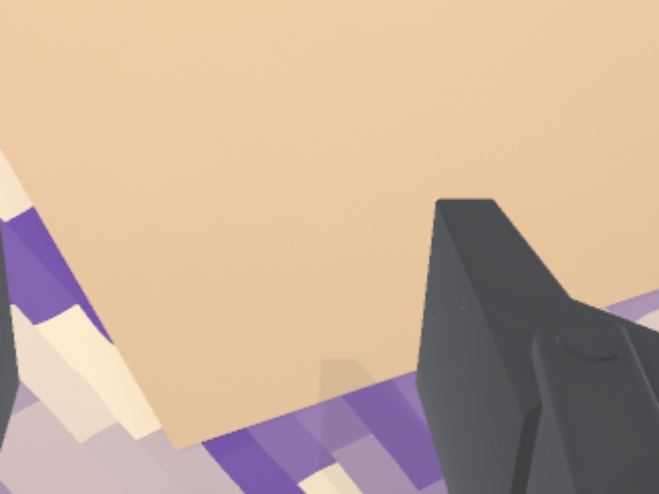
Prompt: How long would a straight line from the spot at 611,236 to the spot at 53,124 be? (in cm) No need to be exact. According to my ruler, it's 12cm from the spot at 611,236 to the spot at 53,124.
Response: 12cm

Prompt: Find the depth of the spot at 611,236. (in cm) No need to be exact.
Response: About 22cm

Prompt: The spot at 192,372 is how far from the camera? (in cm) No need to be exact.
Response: About 23cm

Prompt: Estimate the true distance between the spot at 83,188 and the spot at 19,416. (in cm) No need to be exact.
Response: About 6cm

